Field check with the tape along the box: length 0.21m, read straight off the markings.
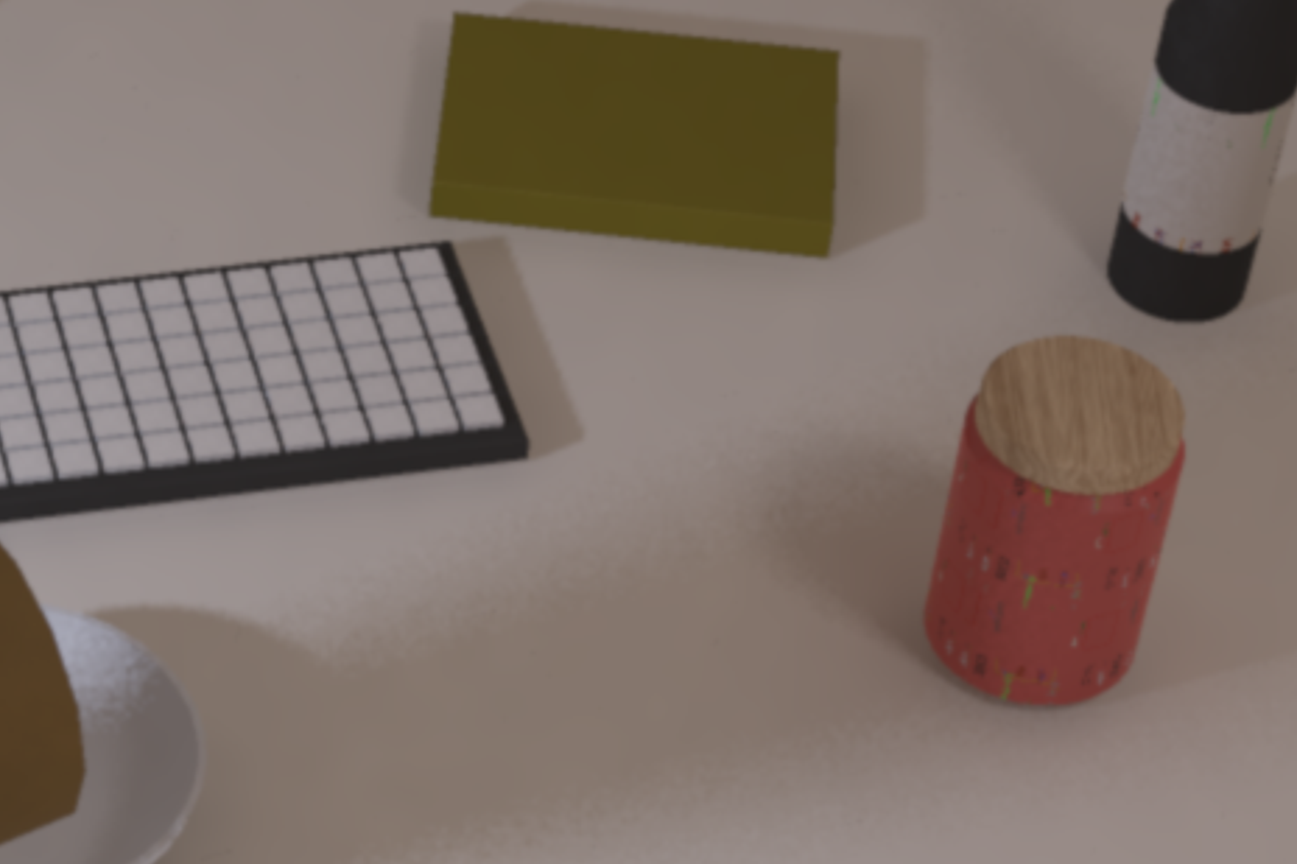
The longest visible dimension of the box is 0.21m.
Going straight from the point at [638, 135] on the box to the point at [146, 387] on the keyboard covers 0.33m.
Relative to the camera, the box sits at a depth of 2.53m.
